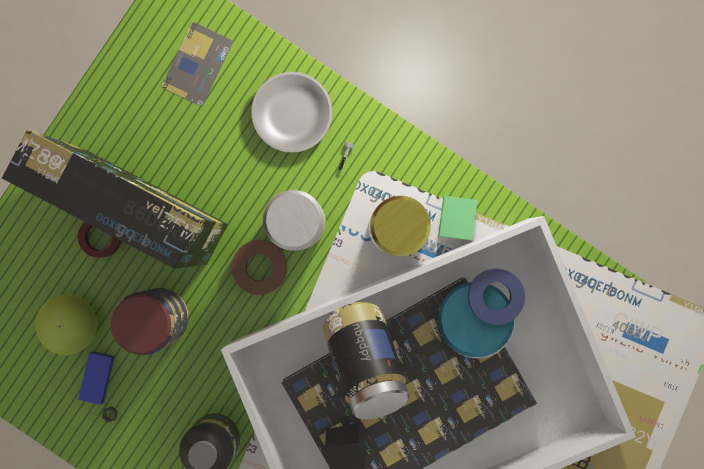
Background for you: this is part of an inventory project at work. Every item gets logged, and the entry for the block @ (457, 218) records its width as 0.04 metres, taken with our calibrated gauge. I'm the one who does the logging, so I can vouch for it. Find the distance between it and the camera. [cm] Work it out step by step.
Physical size = 4.0 cm (your figure)
Endpoints: (441, 216), (474, 220)
Apparent size = sqrt((474 - 441)**2 + (220 - 216)**2) = 33 px
Focal length ~ 1310 px
Distance = focal length * physical size / apparent size = 1310 * 4.0 / 33 = 158.8 cm
